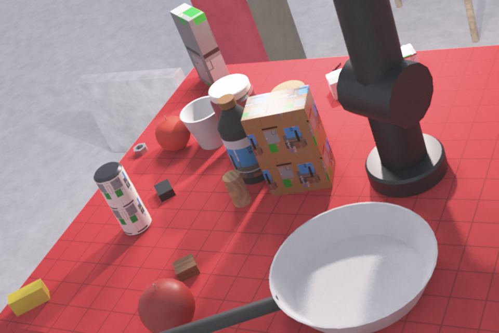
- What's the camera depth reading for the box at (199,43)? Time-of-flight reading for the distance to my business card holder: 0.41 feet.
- 5.3 feet
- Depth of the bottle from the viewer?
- 4.3 feet
